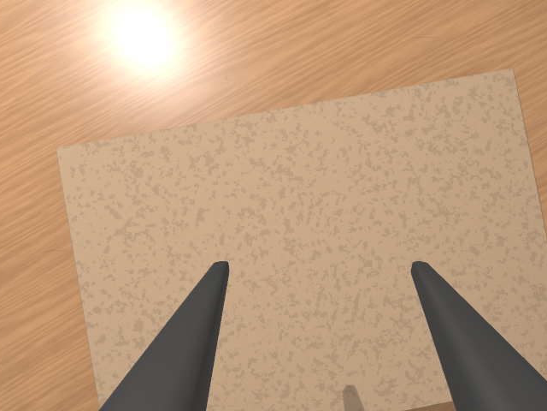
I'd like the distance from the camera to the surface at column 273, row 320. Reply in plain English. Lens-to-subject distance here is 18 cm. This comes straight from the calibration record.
You said it's 18 cm.

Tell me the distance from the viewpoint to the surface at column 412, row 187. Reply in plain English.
18 cm.

